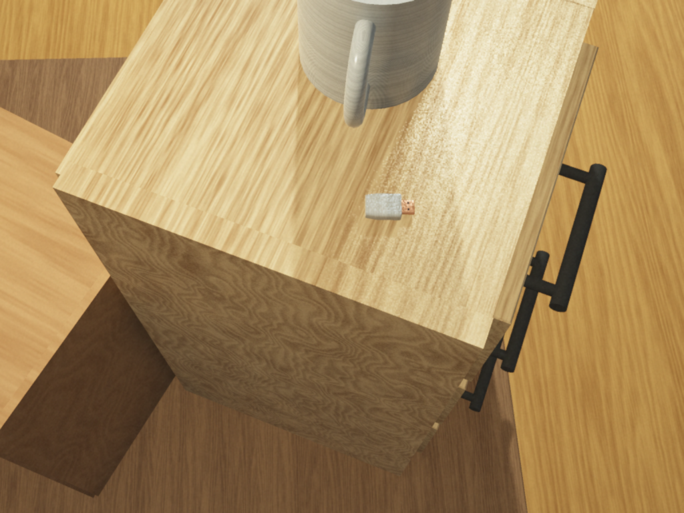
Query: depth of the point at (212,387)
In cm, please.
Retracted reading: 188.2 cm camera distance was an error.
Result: 72.8 cm
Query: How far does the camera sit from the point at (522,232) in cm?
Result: 42 cm
